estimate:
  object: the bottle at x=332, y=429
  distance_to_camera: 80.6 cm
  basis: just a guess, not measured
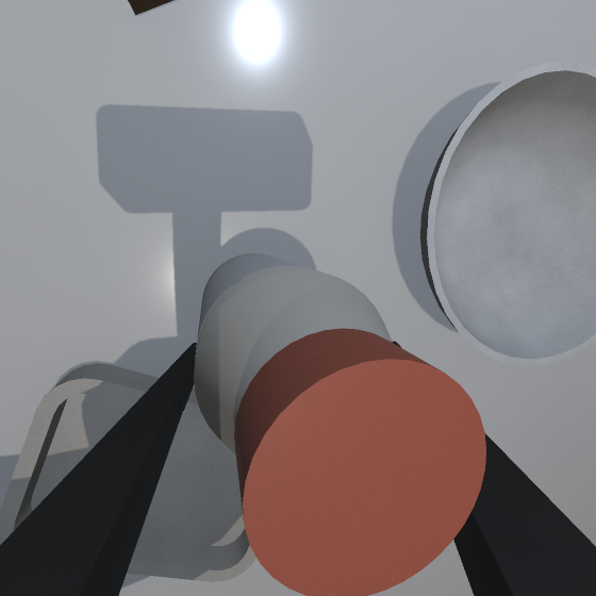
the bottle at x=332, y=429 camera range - 3.6 cm
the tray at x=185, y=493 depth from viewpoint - 15.1 cm
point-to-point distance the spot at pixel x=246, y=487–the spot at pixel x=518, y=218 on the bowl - 18.5 cm
